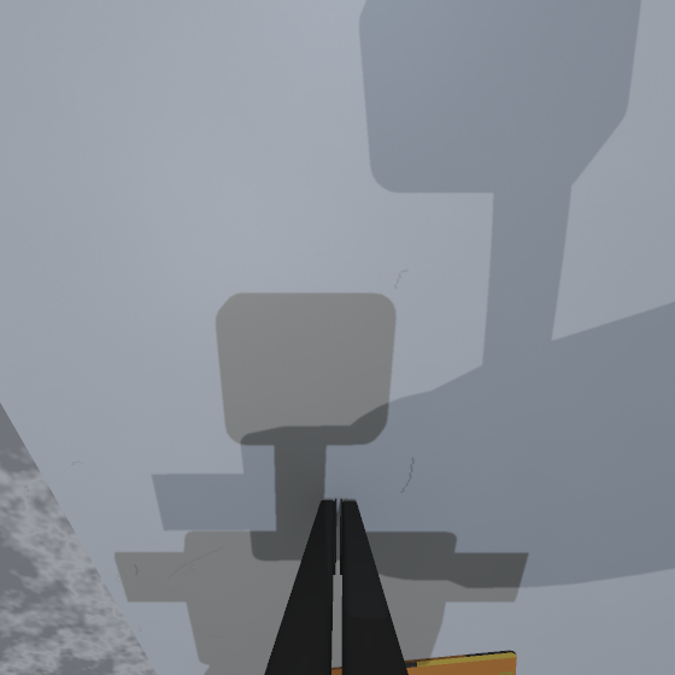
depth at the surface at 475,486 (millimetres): 114
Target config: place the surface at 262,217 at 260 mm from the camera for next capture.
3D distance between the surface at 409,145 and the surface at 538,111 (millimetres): 26
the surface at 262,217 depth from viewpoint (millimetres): 84
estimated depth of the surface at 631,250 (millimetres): 88
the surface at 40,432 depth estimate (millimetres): 105
